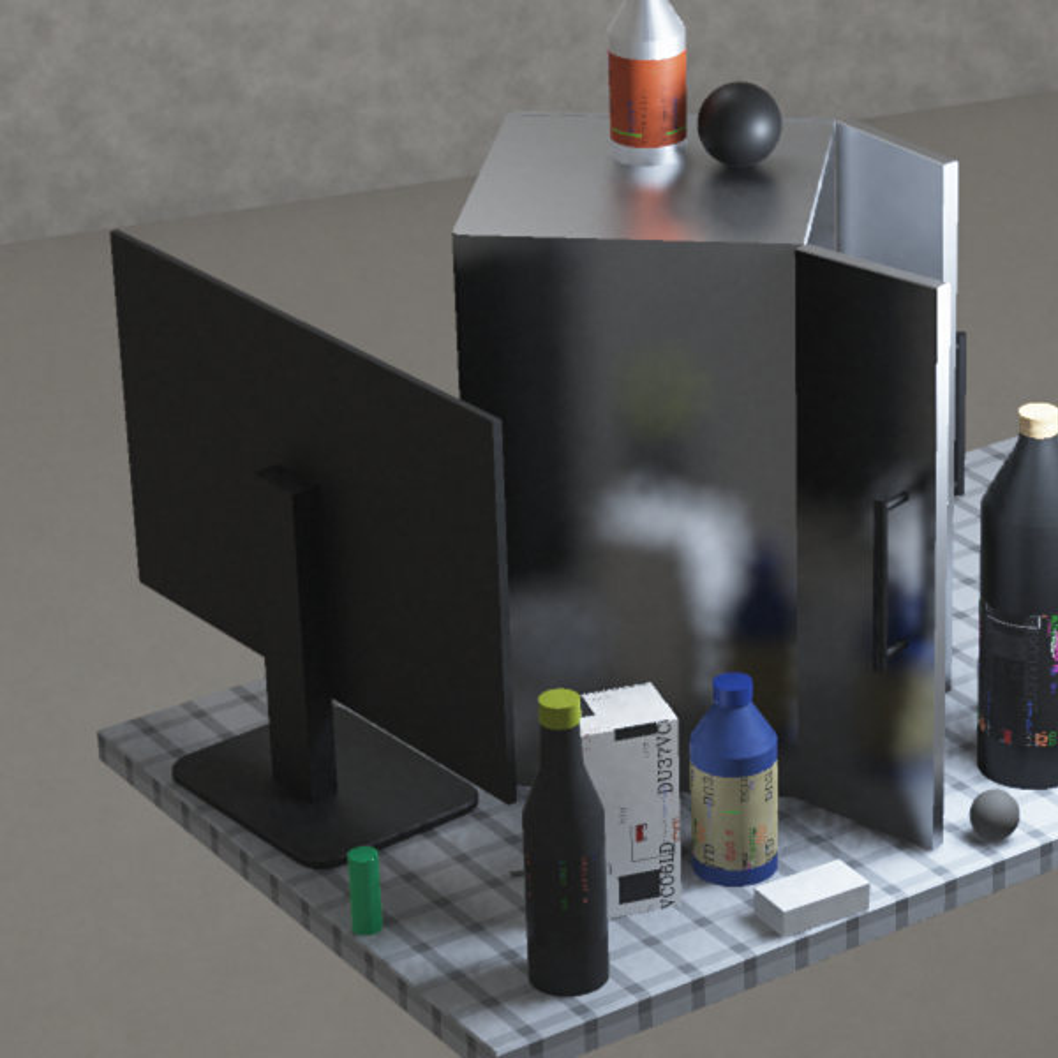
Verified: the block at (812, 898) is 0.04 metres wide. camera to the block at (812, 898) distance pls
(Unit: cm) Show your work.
Physical span ≈ 4.0 cm (from the question)
Edge pixels: (803, 871), (821, 925)
Span in pixels = √((821 − 803)² + (925 − 871)²) = 57 px
Focal length ≈ 4040 px
Distance from the camera = focal length × physical span / span in pixels = 4040 × 4.0 / 57 = 283.5 cm
